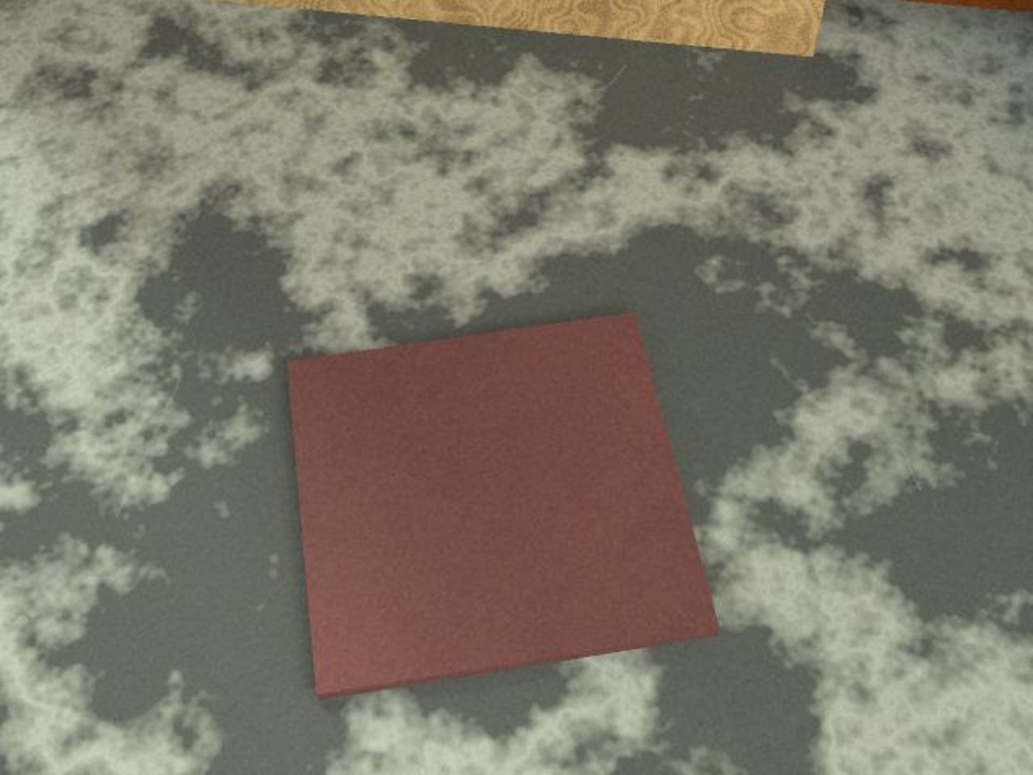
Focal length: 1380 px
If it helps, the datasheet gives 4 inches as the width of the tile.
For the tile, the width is 4 inches.
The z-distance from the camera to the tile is 14.5 inches.
